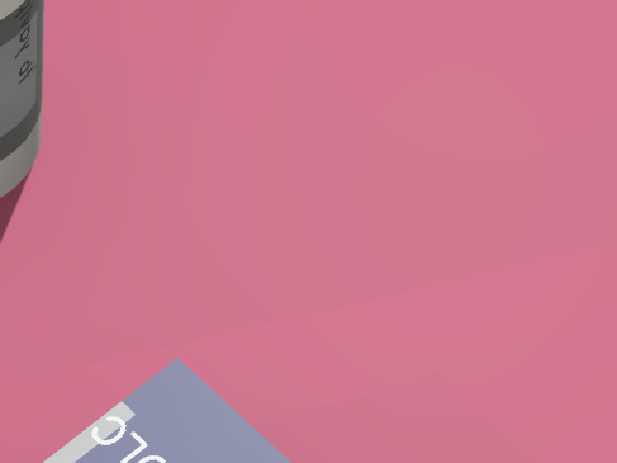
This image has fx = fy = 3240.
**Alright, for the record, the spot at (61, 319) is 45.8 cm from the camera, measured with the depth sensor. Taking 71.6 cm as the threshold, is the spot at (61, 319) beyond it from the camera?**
no

